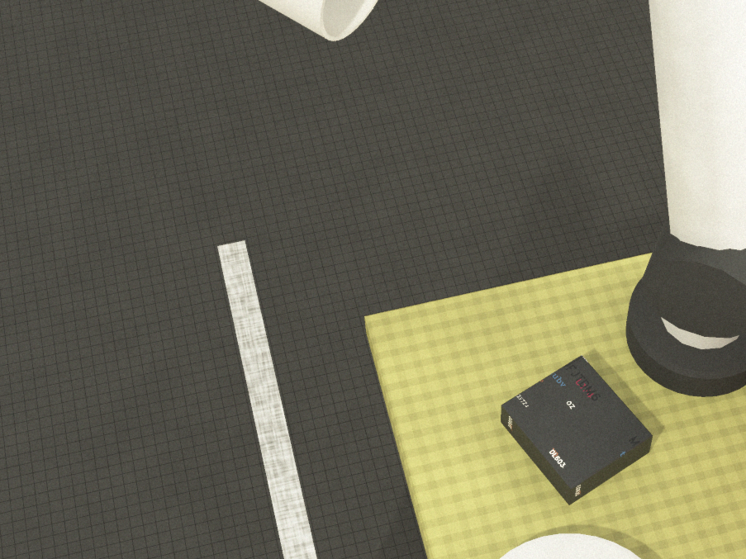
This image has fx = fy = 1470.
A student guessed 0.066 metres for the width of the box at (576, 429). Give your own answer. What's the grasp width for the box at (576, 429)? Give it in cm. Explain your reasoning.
Distance from the camera ≈ 109.4 cm
Edge pixels: (533, 462), (616, 395)
Size in pixels = √((616 − 533)² + (462 − 395)²) = 107 px
Physical size = distance from the camera × size in pixels ÷ focal length = 109.4 × 107 ÷ 1470 = 8.0 cm
